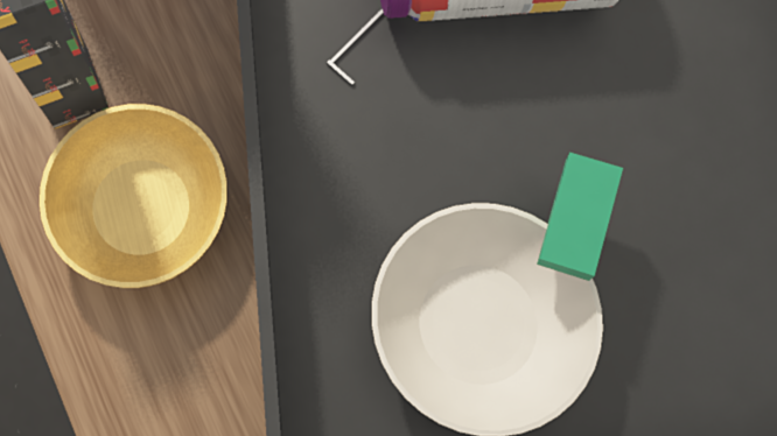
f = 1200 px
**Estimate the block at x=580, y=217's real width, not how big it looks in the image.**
1.3 inches.

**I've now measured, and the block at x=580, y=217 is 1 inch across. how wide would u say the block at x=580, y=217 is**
1 inch.

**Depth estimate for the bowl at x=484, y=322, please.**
22.7 inches.

